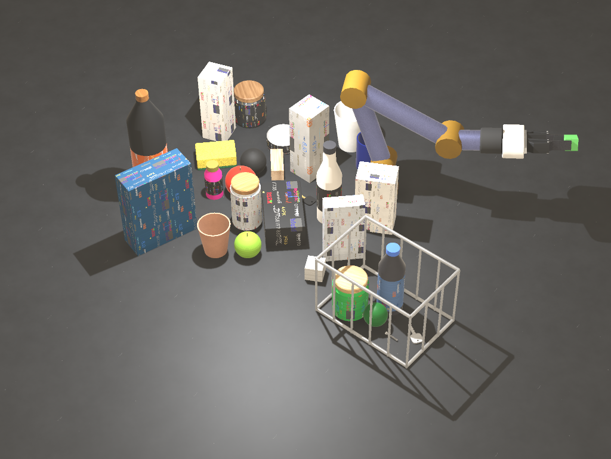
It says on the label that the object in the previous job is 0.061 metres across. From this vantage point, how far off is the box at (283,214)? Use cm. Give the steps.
Physical size: about 9.5 cm
Edge pixels: (263, 215), (303, 212)
Size in pixels = sqrt((303 - 263)^2 + (215 - 212)^2) = 40 px
Focal length: about 1260 px
Distance from the camera = focal length * physical size / size in pixels = 1260 * 9.5 / 40 = 299.2 cm
